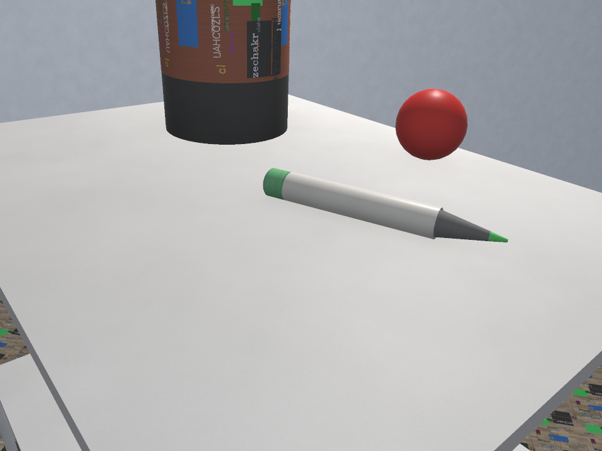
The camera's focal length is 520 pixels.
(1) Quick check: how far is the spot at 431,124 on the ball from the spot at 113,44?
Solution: approximately 240.8 centimeters
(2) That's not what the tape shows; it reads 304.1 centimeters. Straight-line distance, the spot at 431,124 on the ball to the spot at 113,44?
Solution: 304.1 centimeters
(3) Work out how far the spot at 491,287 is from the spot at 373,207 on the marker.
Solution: approximately 8 centimeters
